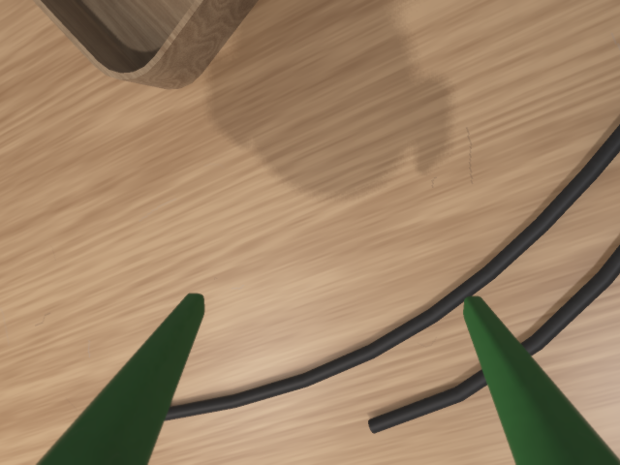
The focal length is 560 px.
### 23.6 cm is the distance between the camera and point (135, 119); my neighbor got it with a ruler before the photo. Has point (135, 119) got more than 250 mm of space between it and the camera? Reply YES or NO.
NO

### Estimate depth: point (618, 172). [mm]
178

